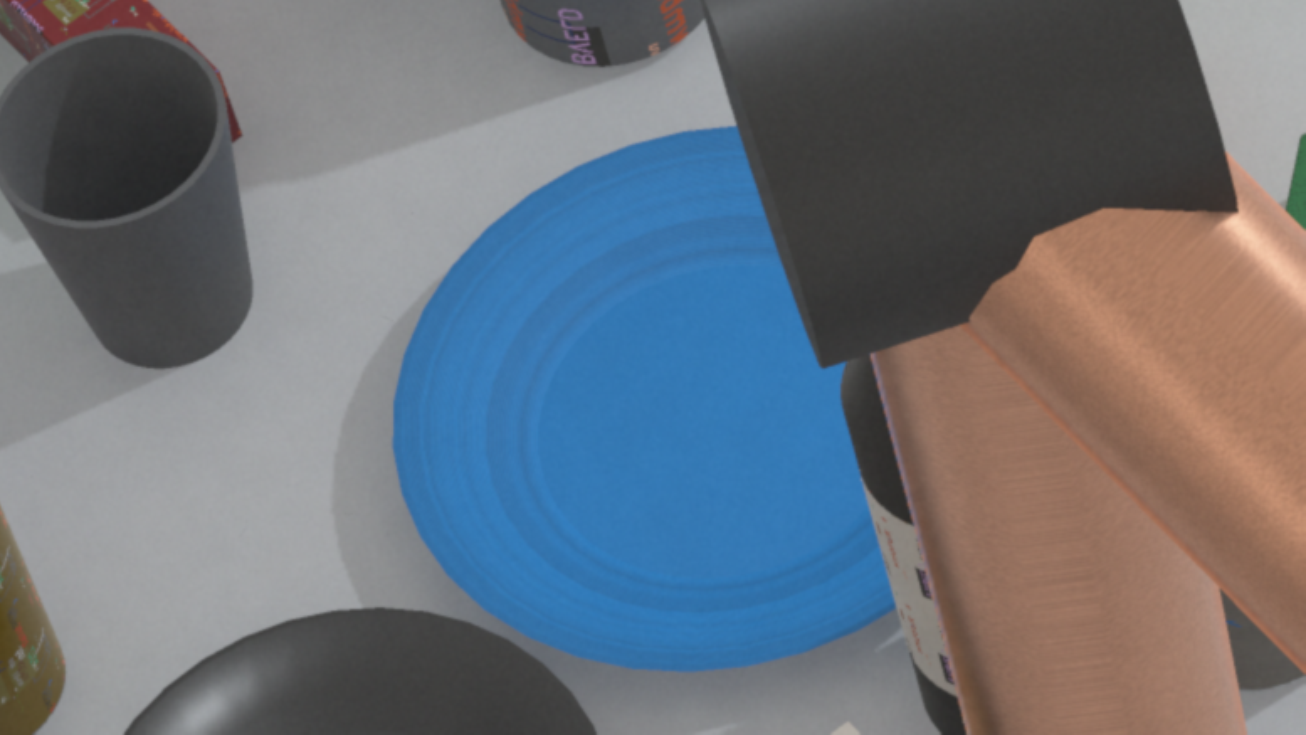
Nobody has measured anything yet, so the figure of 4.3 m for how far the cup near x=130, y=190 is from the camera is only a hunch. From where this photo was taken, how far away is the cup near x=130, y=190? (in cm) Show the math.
Real size ≈ 13.0 cm
Endpoints: (91, 33), (142, 365)
Size in the image = sqrt((142 - 91)^2 + (365 - 33)^2) = 336 px
Focal length ≈ 8190 px
Depth = focal length * real size / size in the image = 8190 * 13.0 / 336 = 316.9 cm
